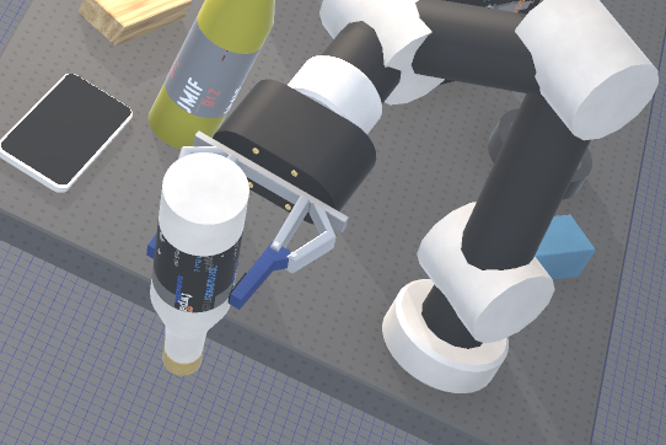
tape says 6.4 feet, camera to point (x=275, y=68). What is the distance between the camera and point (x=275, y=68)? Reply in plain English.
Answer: The z-distance from the camera to point (x=275, y=68) is 6.4 feet.
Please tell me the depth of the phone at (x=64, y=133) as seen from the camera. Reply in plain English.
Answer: The depth of the phone at (x=64, y=133) is 5.9 feet.
